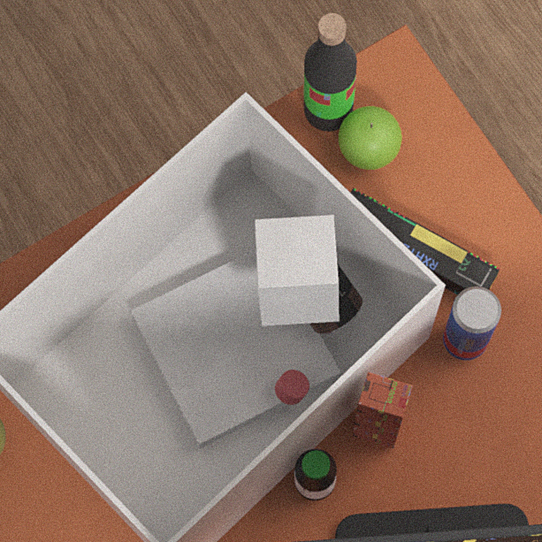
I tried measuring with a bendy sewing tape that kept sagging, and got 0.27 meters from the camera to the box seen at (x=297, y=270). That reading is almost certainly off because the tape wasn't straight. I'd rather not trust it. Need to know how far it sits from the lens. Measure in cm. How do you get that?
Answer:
Physical size ≈ 11.7 cm
Edges: (294, 218), (300, 323)
Size in the image = √((300 - 294)² + (323 - 218)²) = 105 px
Focal length ≈ 1630 px
Distance from the camera = focal length · physical size / size in the image = 1630 · 11.7 / 105 = 181.6 cm
